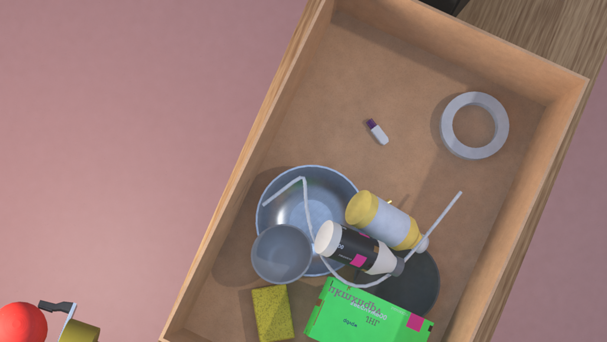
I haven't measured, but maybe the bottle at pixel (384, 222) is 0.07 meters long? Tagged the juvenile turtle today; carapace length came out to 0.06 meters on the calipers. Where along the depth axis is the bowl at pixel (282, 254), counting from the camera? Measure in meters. Around 1.45 meters.
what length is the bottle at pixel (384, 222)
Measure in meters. Around 0.13 meters.
